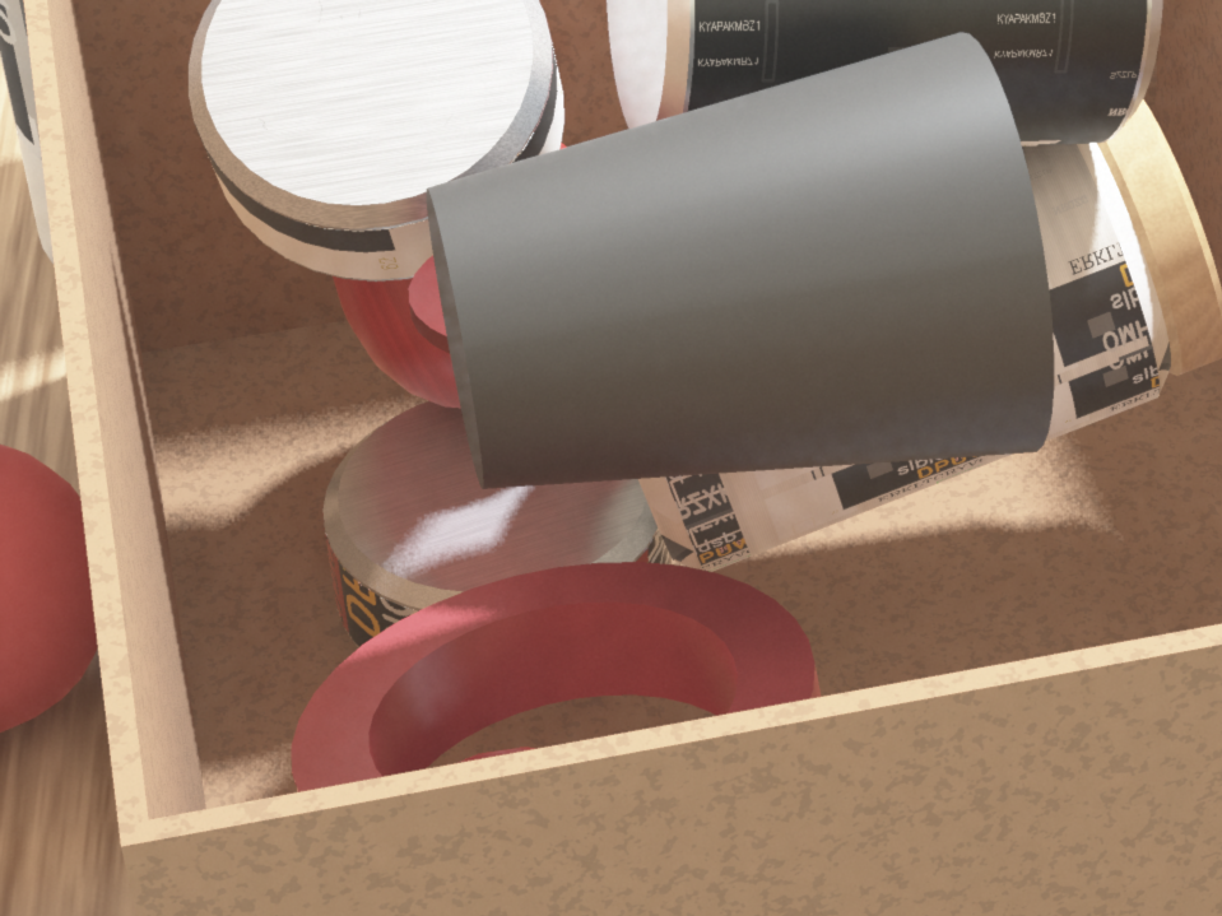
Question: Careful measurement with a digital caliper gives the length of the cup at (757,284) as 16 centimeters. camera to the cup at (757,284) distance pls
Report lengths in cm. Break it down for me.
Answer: Actual size ≈ 16.0 cm (given)
Edge pixels: (447, 342), (1040, 234)
Size in pixels = √((1040 − 447)² + (342 − 234)²) = 603 px
Focal length ≈ 3390 px
Depth = focal length × actual size ÷ size in pixels = 3390 × 16.0 ÷ 603 = 90.0 cm
